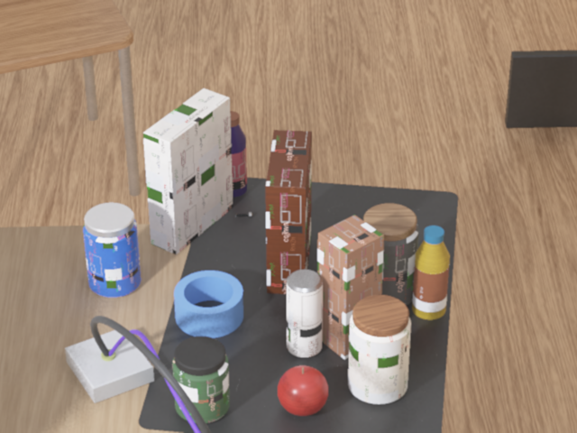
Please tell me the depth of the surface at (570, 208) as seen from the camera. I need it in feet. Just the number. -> 12.8
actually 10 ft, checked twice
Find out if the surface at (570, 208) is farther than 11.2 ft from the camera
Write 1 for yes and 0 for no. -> 0
